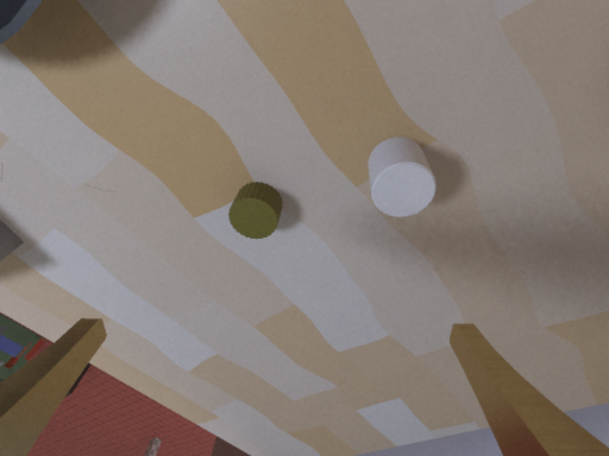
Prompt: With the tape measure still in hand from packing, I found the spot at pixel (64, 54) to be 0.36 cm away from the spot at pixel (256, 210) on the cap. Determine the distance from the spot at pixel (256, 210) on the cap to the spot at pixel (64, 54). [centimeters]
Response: 0.36 cm can't be right. It looks like about 10.8 cm.

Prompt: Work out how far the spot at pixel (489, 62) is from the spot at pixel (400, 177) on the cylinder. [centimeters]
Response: ~5.8 cm.

